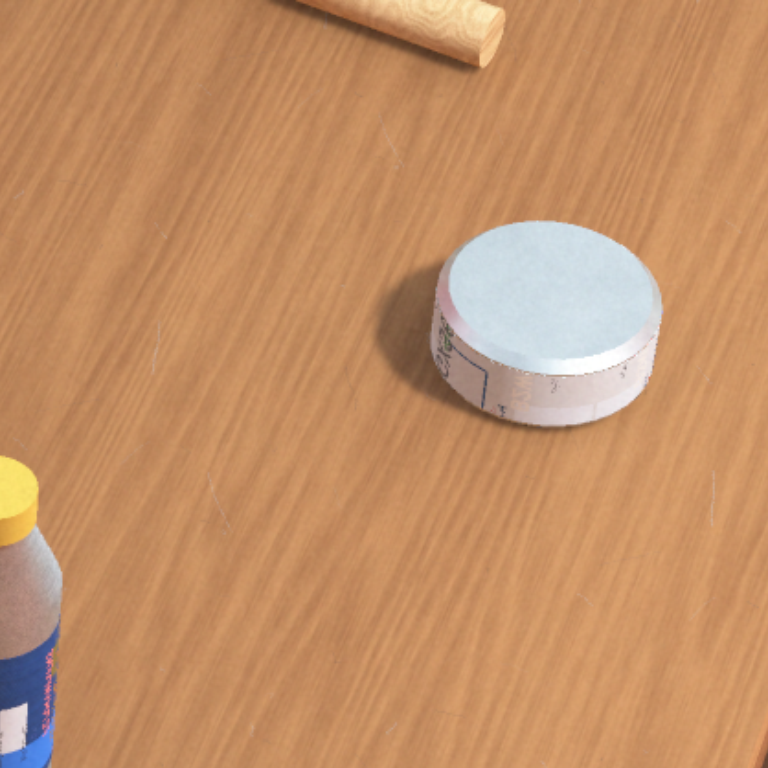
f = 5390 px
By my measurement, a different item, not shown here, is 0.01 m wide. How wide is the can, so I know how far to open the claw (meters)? About 0.08 m
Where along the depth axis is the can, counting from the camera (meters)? About 2.01 m
